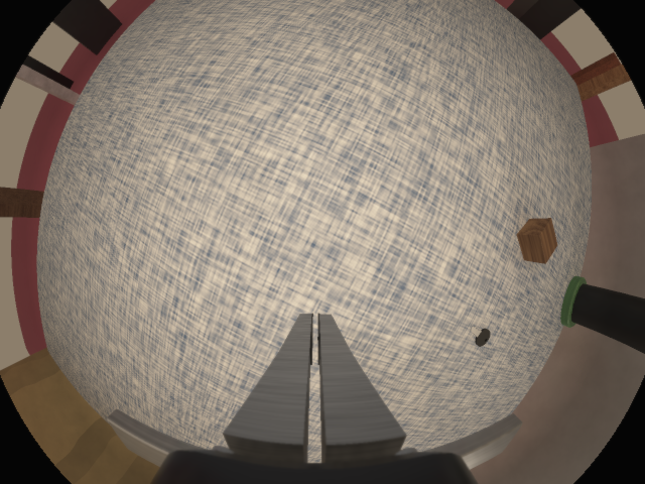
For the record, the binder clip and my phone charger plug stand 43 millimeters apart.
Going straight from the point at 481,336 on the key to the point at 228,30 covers 458 millimeters.
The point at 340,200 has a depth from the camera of 169 millimeters.
